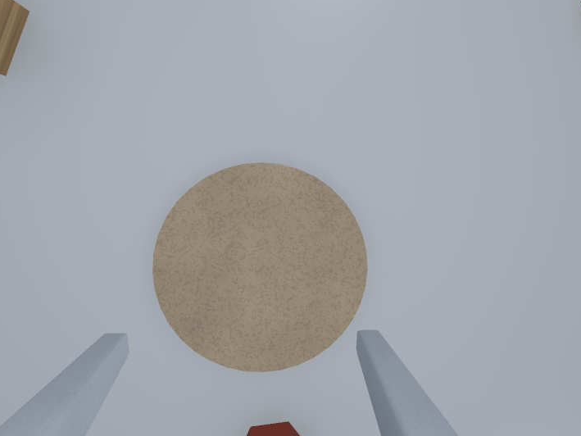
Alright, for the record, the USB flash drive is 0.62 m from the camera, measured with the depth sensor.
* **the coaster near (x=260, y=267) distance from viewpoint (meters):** 0.171
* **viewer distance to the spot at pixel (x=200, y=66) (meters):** 0.163
